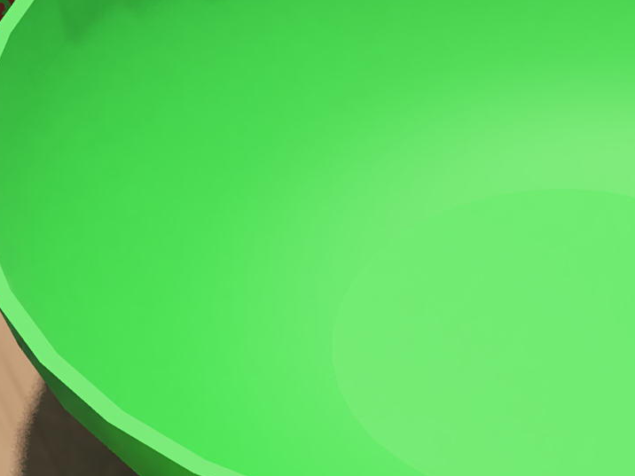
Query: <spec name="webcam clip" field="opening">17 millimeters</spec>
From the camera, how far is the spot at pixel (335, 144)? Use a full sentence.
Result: Measured from the camera, the spot at pixel (335, 144) is 591 millimeters away.
